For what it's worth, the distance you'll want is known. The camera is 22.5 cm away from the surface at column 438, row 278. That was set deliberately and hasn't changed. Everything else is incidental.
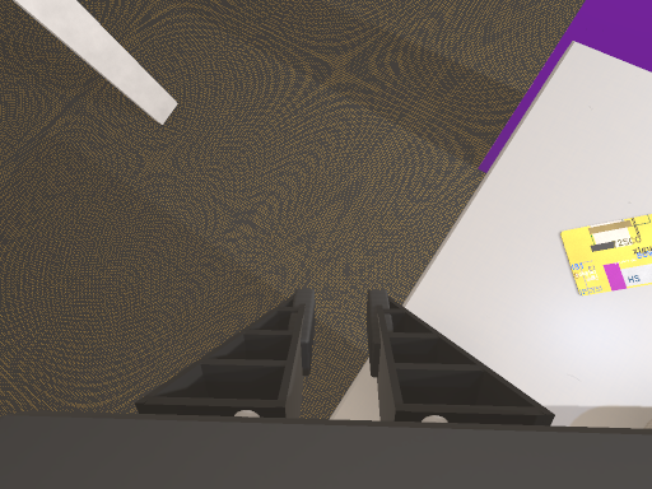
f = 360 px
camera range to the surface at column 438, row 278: 22.5 cm
